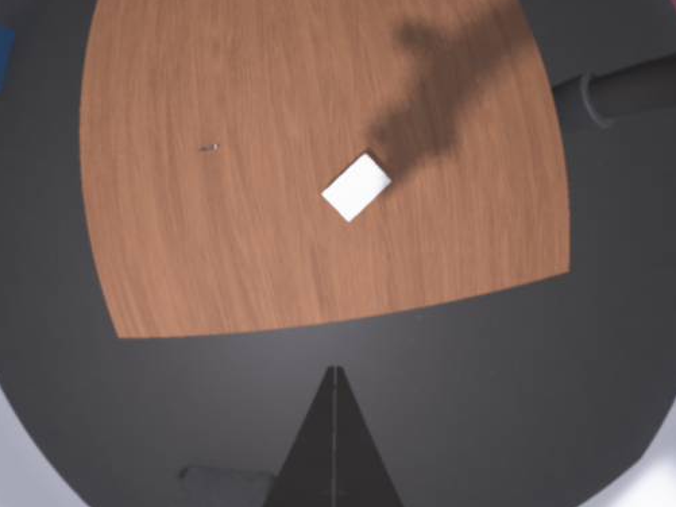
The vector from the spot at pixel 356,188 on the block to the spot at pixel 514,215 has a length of 19.9 cm.
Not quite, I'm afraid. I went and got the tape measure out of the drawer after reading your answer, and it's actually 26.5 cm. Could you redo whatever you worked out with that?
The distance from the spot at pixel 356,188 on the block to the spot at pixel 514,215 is 26.5 cm.
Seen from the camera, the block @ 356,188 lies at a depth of 36 cm.
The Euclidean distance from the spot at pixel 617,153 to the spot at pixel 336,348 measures 231.1 cm.
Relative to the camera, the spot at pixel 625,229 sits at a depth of 127.2 cm.
